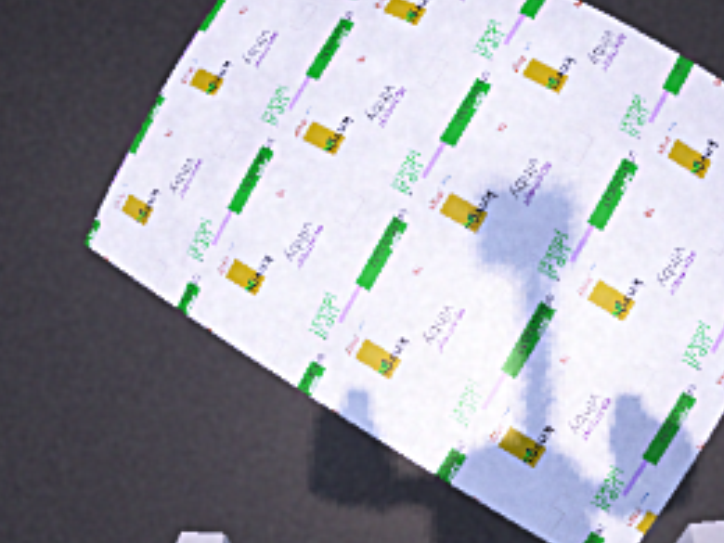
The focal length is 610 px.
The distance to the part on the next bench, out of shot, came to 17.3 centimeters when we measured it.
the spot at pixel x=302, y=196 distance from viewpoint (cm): 26.2
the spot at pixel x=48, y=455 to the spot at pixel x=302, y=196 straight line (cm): 19.6
